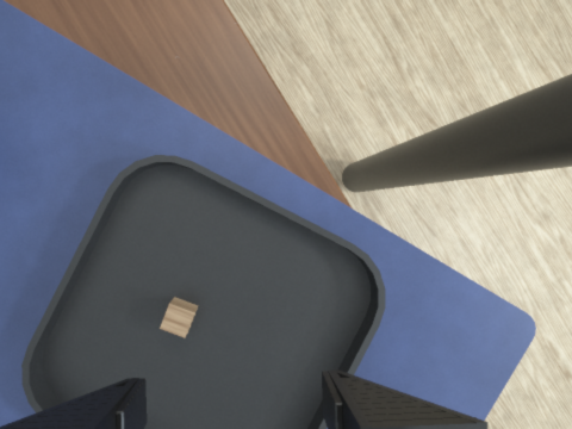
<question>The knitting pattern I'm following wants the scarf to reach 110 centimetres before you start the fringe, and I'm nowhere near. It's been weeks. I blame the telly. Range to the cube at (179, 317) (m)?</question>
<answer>0.292 m</answer>
